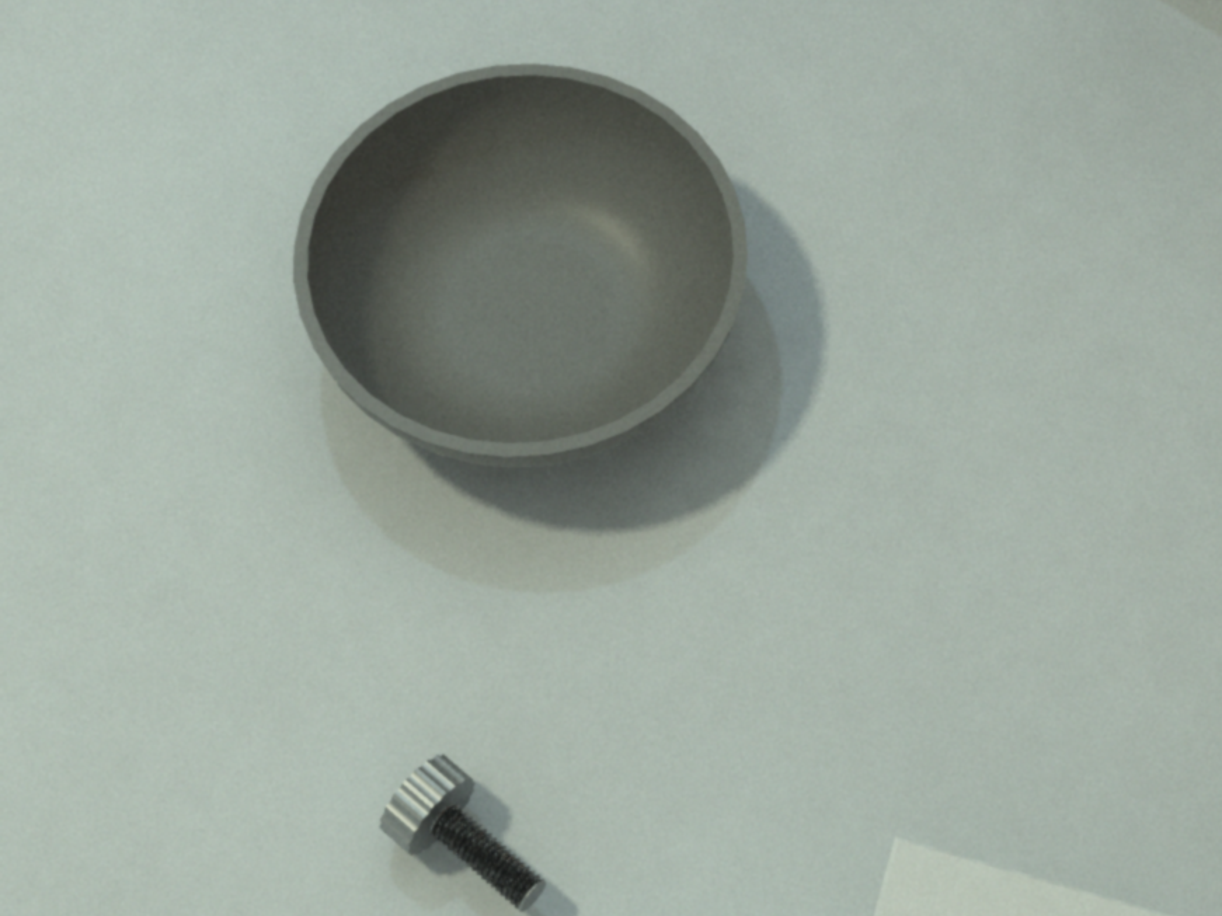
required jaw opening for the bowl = 10 centimeters
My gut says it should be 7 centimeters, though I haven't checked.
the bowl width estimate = 10 centimeters
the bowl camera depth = 58 centimeters
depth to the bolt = 51 centimeters
